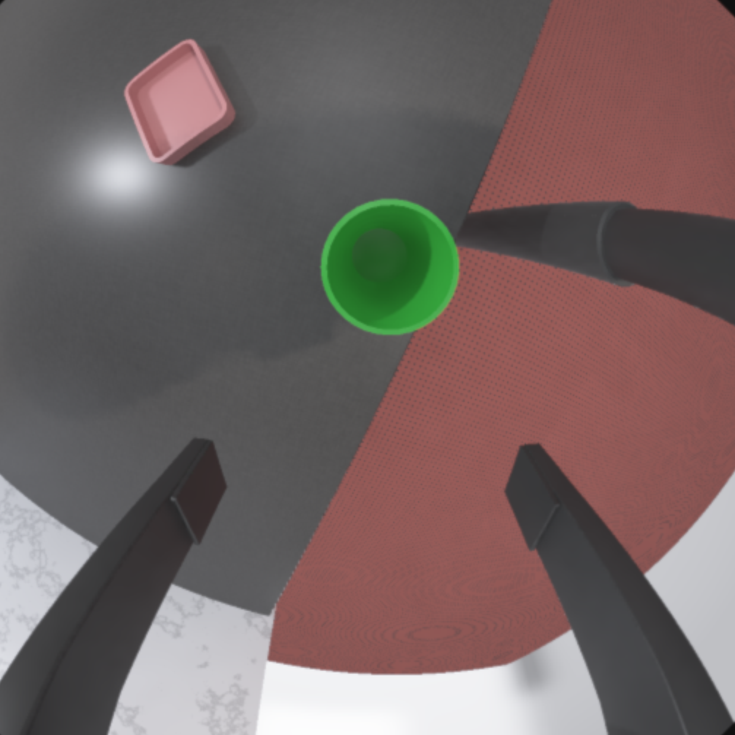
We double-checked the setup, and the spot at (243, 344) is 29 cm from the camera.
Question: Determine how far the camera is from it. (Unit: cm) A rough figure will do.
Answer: It's 29 cm.

